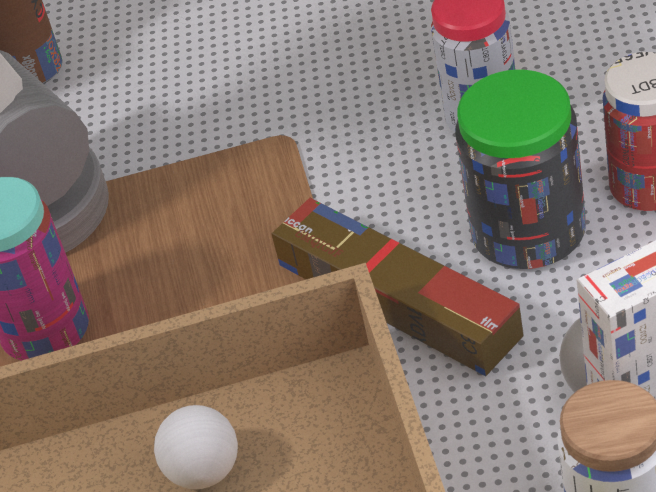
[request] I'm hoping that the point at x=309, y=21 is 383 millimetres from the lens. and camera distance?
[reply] 1630 millimetres.
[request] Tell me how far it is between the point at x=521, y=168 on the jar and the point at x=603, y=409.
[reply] 226 millimetres.
